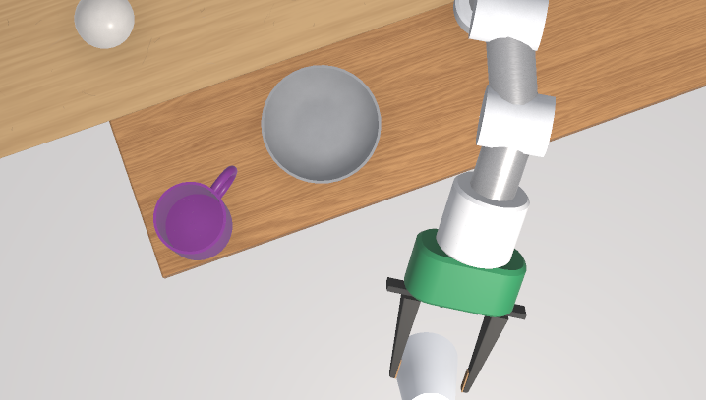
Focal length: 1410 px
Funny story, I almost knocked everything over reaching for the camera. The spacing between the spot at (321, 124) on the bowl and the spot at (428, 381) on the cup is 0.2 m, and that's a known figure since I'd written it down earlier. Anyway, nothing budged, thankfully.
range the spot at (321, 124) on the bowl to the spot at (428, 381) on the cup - 0.2 m.
